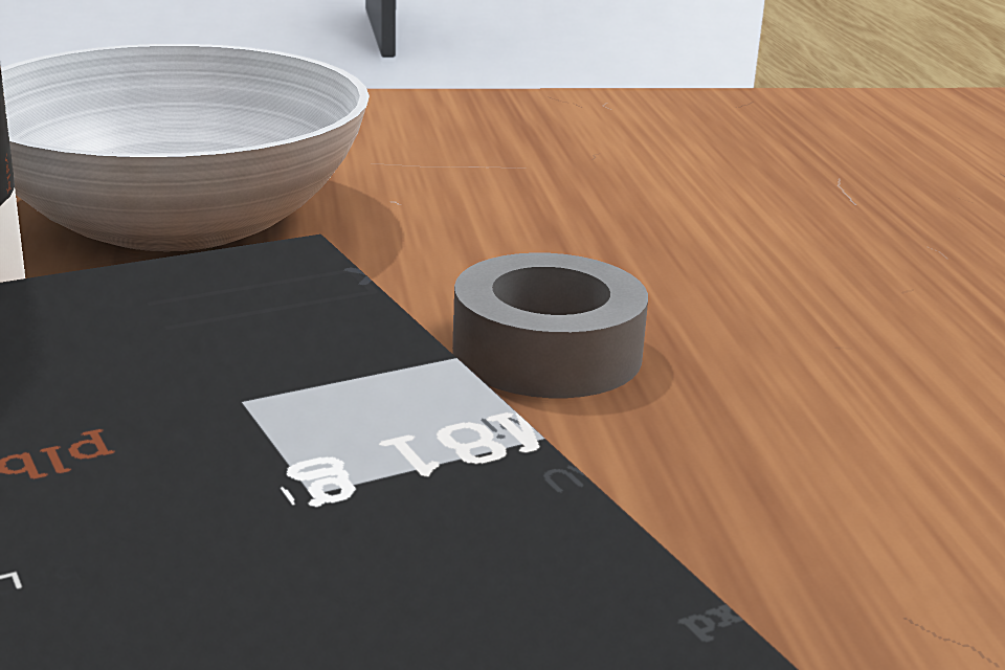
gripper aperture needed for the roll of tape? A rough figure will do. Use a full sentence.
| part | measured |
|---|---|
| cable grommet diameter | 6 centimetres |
The physical width of the roll of tape comes out to 5 centimetres.
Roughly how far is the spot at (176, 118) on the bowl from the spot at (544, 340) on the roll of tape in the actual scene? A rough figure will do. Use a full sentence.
Measured point to point, the spot at (176, 118) on the bowl and the spot at (544, 340) on the roll of tape are 21 centimetres apart.
